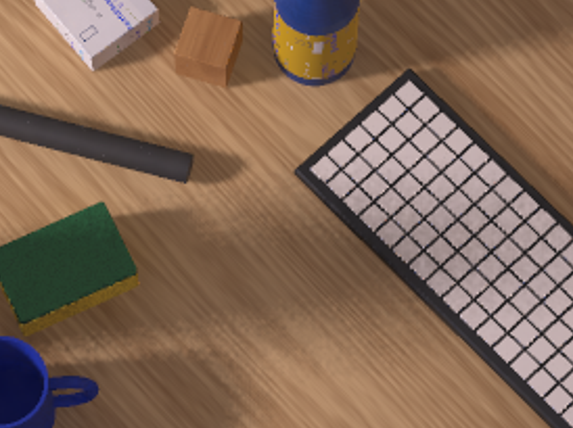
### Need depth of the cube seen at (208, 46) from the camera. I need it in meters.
2.37 meters

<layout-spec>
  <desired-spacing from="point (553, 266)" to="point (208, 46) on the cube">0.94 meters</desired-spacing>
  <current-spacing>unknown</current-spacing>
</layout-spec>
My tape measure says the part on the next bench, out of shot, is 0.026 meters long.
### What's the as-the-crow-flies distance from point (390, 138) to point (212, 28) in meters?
0.17 meters

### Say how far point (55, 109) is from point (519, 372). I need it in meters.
0.44 meters

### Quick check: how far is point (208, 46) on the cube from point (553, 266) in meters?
0.33 meters

